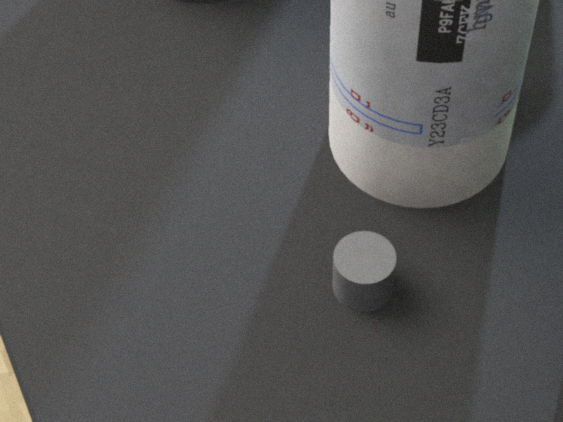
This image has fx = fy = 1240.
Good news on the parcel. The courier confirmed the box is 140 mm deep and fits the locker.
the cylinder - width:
23 mm
